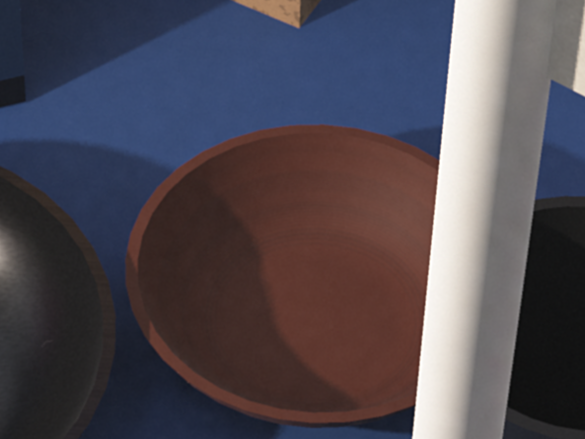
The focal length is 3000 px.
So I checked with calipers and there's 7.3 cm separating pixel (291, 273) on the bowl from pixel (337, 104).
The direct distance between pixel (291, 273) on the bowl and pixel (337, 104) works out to 7.3 cm.
